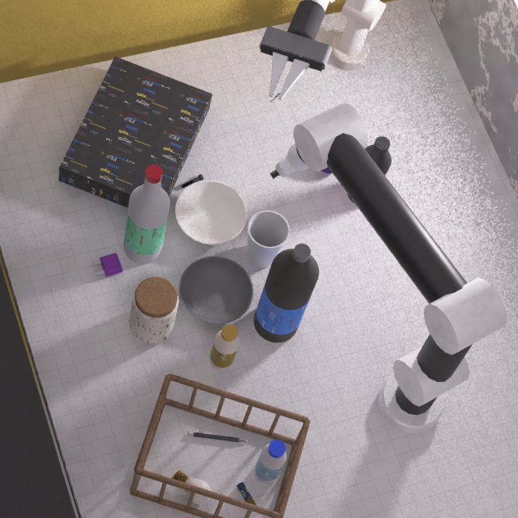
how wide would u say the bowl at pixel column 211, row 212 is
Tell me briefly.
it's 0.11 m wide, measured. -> 0.11 m
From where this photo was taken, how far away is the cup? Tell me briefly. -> 2.35 m from the camera.
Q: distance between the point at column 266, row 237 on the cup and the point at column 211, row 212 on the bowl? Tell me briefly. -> 0.1 m
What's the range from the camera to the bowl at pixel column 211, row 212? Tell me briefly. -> 2.37 m from the camera.
